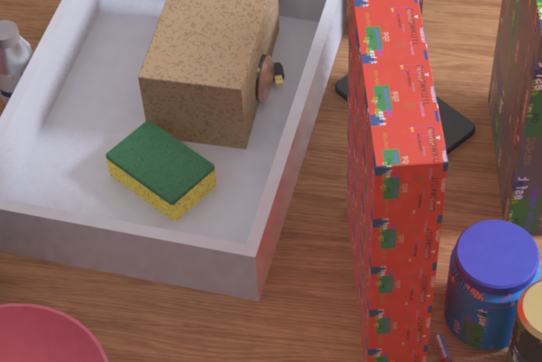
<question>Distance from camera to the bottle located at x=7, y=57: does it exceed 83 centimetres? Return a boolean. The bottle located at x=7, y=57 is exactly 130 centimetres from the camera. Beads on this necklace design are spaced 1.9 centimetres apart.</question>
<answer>true</answer>
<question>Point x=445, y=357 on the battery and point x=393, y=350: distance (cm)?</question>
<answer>about 7.2 centimetres</answer>
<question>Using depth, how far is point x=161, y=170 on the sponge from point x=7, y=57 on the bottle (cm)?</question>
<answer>about 20.6 centimetres</answer>
